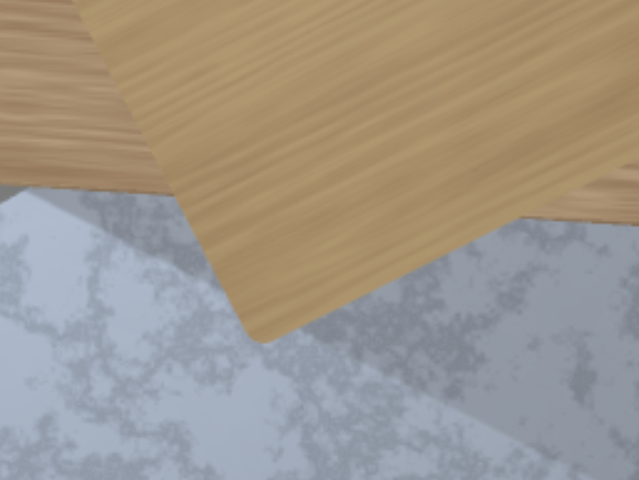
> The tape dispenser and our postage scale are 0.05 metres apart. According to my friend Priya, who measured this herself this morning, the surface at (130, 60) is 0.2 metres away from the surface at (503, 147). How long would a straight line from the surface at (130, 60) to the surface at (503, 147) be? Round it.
0.2 metres
